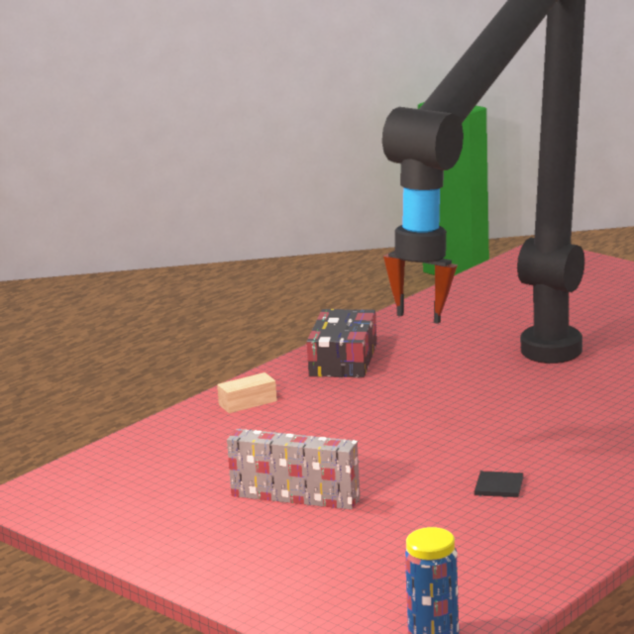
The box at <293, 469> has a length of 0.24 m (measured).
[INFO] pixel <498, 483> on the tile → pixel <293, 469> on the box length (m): 0.37
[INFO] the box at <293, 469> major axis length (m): 0.24
